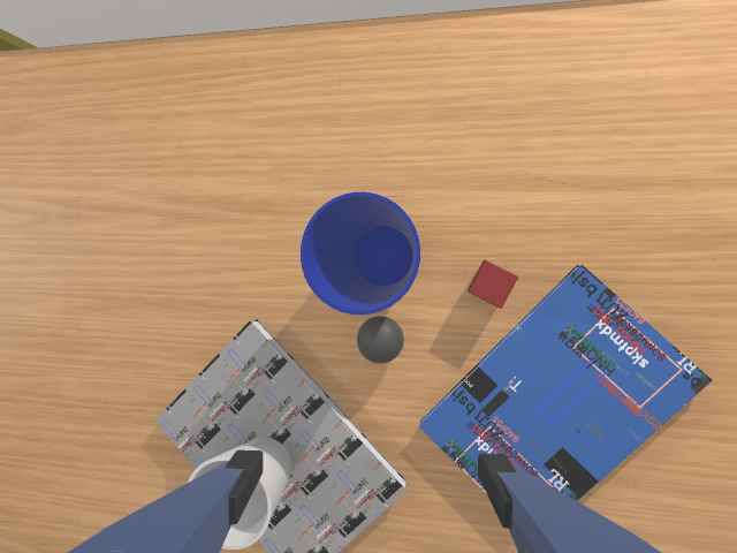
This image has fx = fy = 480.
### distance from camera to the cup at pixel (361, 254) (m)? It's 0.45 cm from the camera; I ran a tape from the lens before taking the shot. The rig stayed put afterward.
It looks closer to 0.452 m, so I'd double-check that 0.45 cm.

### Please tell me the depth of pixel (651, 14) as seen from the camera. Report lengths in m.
0.403 m

